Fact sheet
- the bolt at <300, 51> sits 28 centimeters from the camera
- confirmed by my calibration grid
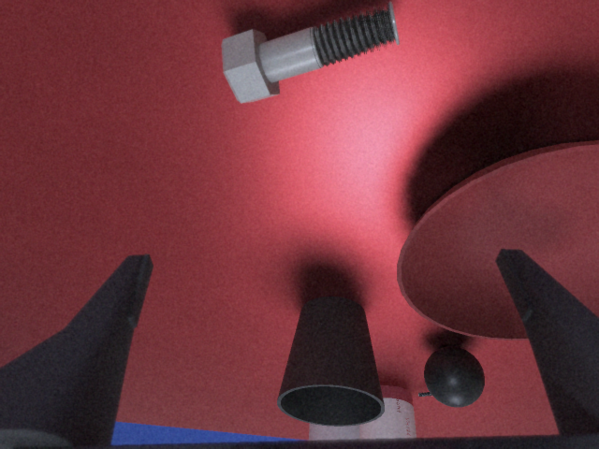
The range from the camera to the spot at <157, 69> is 33 centimeters.
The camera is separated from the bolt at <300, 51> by 28 centimeters.
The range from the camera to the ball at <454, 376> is 55 centimeters.
